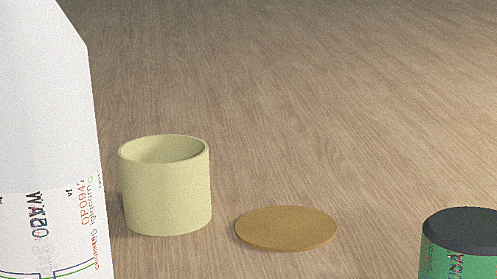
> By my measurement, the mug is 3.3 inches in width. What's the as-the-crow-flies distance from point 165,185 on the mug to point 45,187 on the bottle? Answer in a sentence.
The direct distance between point 165,185 on the mug and point 45,187 on the bottle works out to 10.2 inches.
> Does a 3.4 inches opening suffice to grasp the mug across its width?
Yes
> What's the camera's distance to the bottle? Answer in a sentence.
The camera is separated from the bottle by 17.6 inches.
